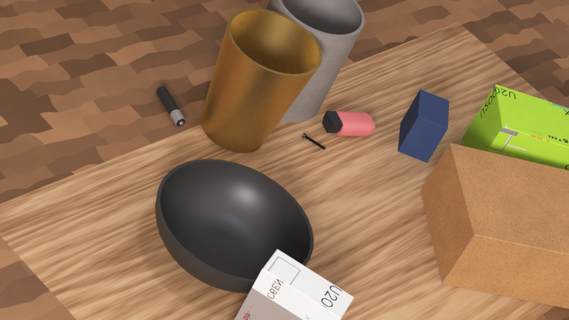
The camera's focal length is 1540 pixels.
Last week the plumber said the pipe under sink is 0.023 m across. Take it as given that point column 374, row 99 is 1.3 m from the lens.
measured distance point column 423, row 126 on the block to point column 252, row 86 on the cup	0.2 m.
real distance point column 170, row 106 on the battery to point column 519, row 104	0.3 m.
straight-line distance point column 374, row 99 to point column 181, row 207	0.3 m.
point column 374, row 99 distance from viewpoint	1.3 m.
